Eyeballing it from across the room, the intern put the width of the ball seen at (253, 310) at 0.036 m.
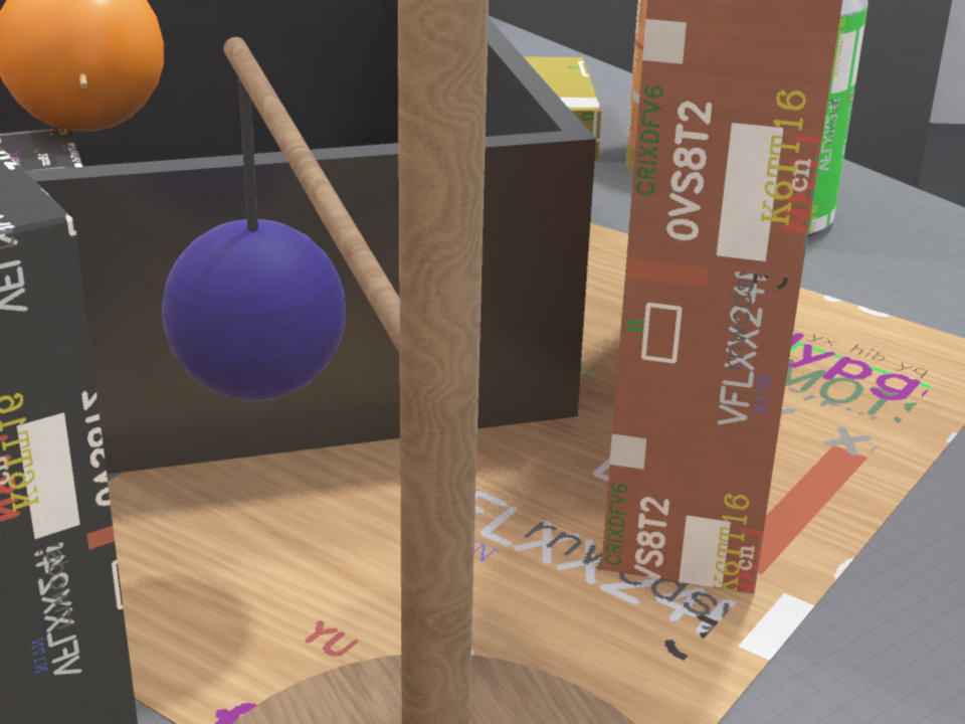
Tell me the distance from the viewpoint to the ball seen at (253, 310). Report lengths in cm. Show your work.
Physical span ≈ 5.5 cm
Opposite edges: (162, 310), (344, 310)
Span in the image = 344 - 162 = 182 px
Focal length ≈ 1460 px
Depth = focal length * physical span / span in the image = 1460 * 5.5 / 182 = 44.1 cm
